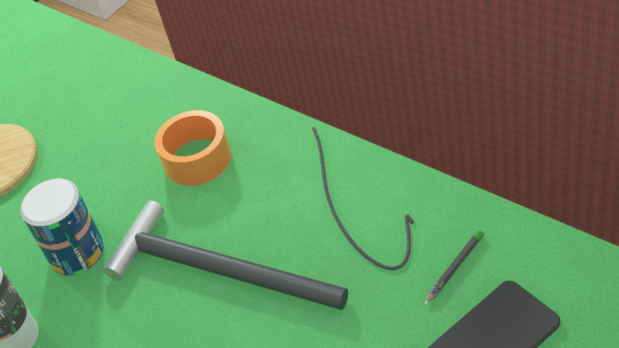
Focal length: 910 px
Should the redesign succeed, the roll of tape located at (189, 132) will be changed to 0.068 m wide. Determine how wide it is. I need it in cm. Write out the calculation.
Depth ≈ 122.1 cm
Endpoints: (160, 161), (225, 135)
Size in pixels = √((225 - 160)² + (161 - 135)²) = 70 px
Physical size = depth × size in pixels / focal length = 122.1 × 70 / 910 = 9.4 cm
